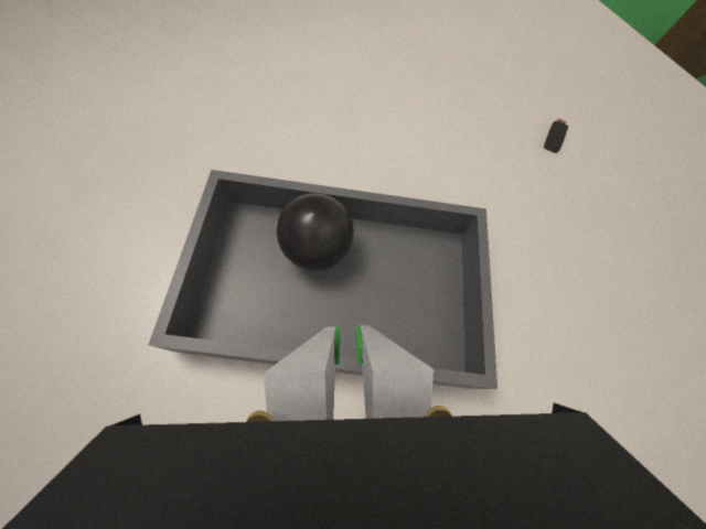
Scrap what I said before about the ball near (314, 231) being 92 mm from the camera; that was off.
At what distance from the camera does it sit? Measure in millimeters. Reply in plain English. The ball near (314, 231) is at a depth of 165 mm.
